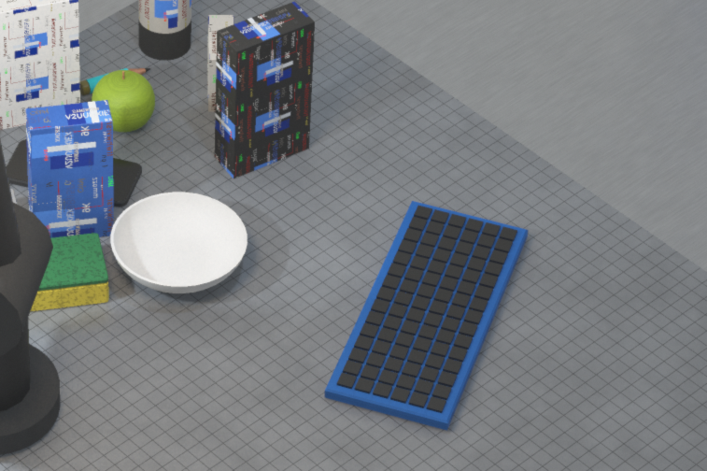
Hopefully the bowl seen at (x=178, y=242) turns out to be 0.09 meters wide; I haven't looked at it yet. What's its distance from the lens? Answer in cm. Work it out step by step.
Actual span ≈ 14.3 cm
Endpoints: (111, 242), (247, 242)
Span in the image = 247 - 111 = 136 px
Focal length ≈ 3160 px
Distance = focal length * actual span / span in the image = 3160 * 14.3 / 136 = 332.3 cm
